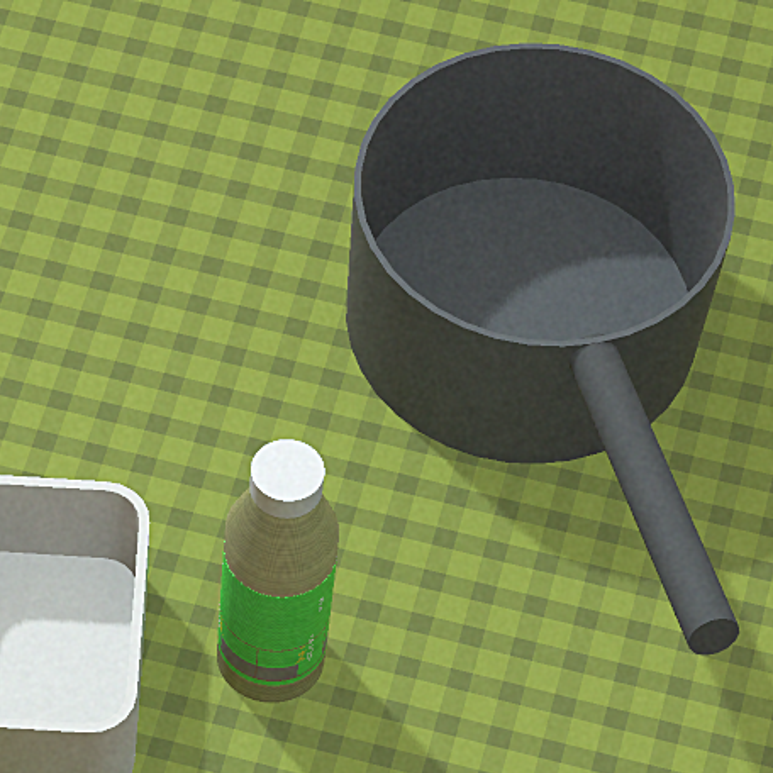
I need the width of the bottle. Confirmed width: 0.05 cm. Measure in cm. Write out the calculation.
0.05 cm can't be right, so I'll go by the picture.
Distance from the camera ~ 152.7 cm
Endpoints: (223, 565), (333, 576)
Span in pixels = sqrt((333 - 223)**2 + (576 - 565)**2) = 111 px
Focal length ~ 3650 px
Physical span = distance from the camera * span in pixels / focal length = 152.7 * 111 / 3650 = 4.6 cm
